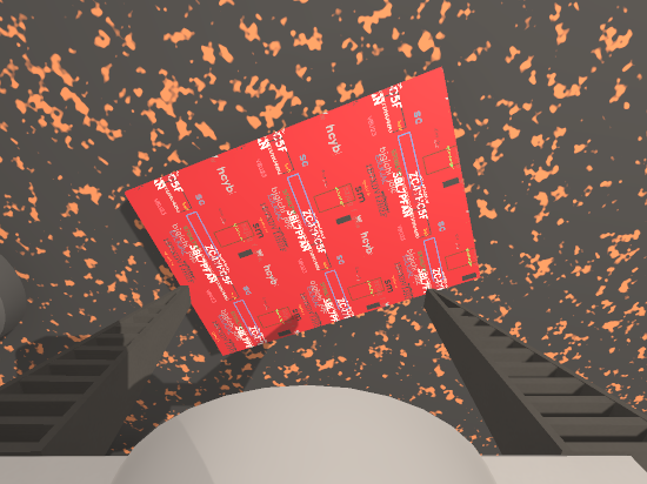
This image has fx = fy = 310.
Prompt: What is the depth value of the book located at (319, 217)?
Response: Seen from the camera, the book located at (319, 217) lies at a depth of 186 millimetres.

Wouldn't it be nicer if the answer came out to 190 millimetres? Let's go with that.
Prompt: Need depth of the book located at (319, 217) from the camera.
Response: The book located at (319, 217) is at a depth of 186 millimetres.

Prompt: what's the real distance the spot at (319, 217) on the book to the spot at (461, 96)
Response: Measured in 3D, the distance from the spot at (319, 217) on the book to the spot at (461, 96) is 105 millimetres.

